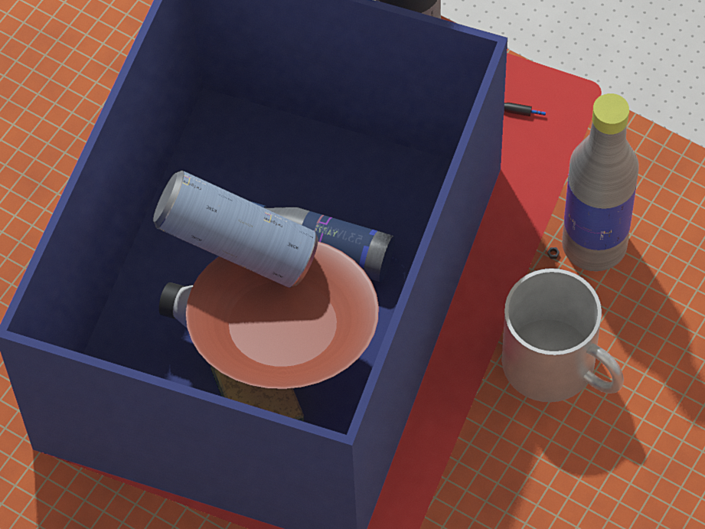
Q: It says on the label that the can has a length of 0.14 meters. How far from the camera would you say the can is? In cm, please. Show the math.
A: Actual size = 14.0 cm (your figure)
Endpoints: (162, 196), (310, 263)
Size in the image = √((310 - 162)² + (263 - 196)²) = 162 px
Focal length ≈ 2480 px
Distance = focal length · actual size / size in the image = 2480 · 14.0 / 162 = 214.3 cm
